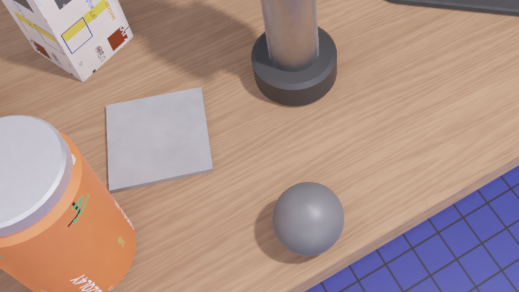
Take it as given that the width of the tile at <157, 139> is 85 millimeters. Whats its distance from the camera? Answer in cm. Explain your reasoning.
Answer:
True size = 8.5 cm (from the question)
Edges: (108, 149), (207, 130)
Apparent size = sqrt((207 - 108)^2 + (149 - 130)^2) = 101 px
Focal length ≈ 620 px
Depth = focal length * true size / apparent size = 620 * 8.5 / 101 = 52.2 cm
